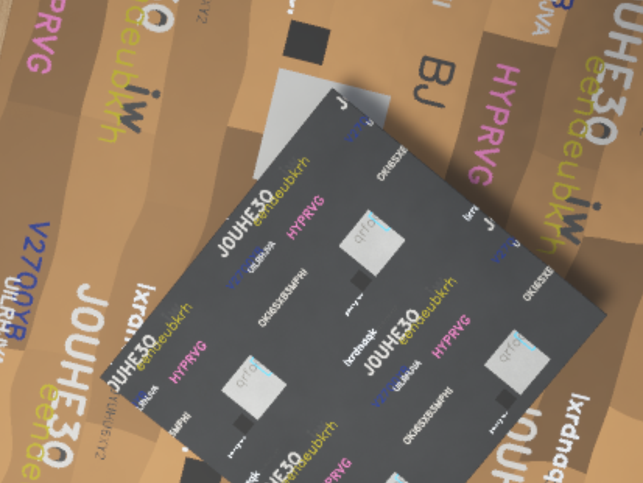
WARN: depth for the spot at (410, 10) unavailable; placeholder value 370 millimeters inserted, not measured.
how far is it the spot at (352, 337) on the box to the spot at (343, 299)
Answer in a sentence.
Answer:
In the real scene, the spot at (352, 337) on the box and the spot at (343, 299) are separated by 24 millimeters, point to point.
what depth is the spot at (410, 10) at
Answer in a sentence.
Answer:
Along the camera's viewing axis, the spot at (410, 10) is 410 millimeters out.
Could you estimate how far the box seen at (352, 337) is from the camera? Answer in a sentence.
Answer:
The range from the camera to the box seen at (352, 337) is 386 millimeters.
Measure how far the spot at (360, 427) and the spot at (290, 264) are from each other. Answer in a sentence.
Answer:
A string stretched from the spot at (360, 427) to the spot at (290, 264) would measure 111 millimeters.
